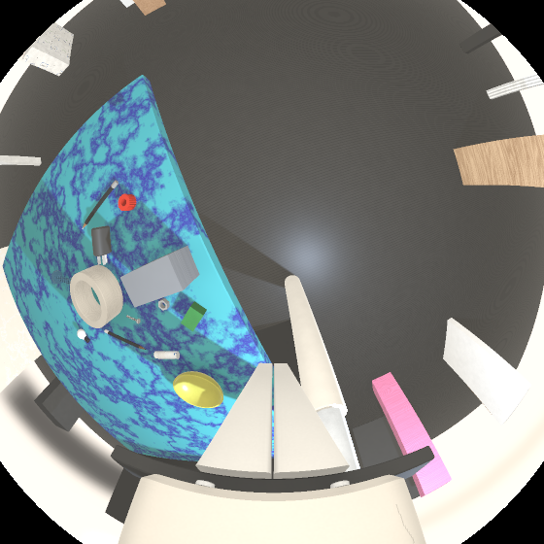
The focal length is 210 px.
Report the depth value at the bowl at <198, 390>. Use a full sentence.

The z-distance from the camera to the bowl at <198, 390> is 34.6 cm.

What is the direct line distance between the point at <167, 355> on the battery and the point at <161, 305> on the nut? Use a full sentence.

The straight-line distance between the point at <167, 355> on the battery and the point at <161, 305> on the nut is 9.5 cm.

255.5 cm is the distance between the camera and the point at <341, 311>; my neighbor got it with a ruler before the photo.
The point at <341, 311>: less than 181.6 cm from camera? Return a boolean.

false

